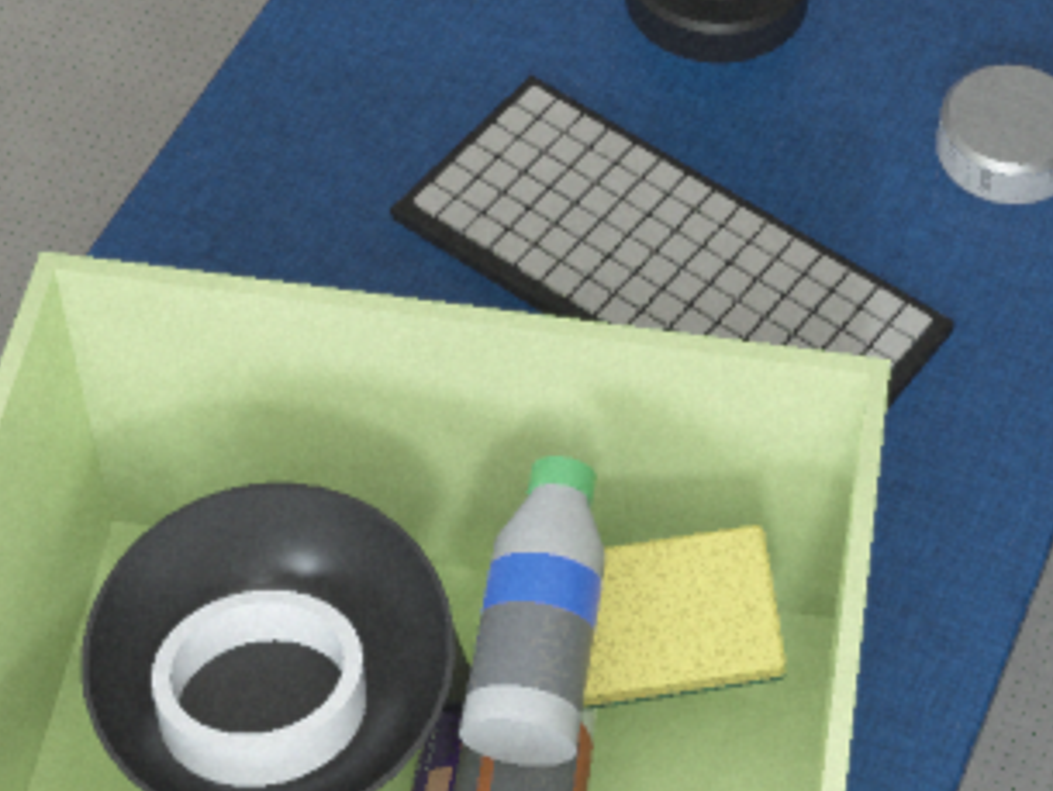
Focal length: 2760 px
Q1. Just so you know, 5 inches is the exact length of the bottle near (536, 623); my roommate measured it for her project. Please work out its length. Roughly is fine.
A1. 5 inches

